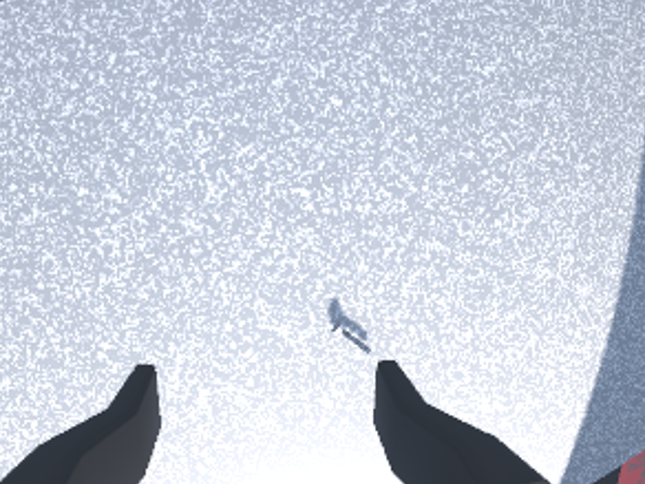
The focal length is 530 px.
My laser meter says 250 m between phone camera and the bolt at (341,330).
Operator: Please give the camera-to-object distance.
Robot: It looks closer to 253 millimeters, so I'd double-check that 250 m.
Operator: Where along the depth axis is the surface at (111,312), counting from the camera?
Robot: 240 millimeters.
